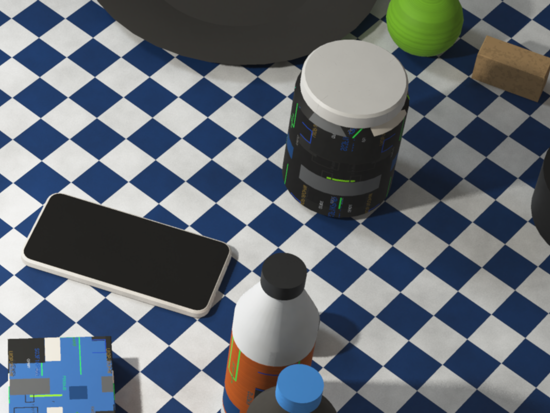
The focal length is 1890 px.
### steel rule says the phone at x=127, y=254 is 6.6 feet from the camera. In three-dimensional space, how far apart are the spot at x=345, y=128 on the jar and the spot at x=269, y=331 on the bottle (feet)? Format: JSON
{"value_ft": 1}

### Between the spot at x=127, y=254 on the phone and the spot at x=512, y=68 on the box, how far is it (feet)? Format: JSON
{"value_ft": 1.7}

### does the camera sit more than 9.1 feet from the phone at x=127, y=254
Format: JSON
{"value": false}

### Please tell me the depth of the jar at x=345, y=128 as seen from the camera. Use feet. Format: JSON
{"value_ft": 6.5}

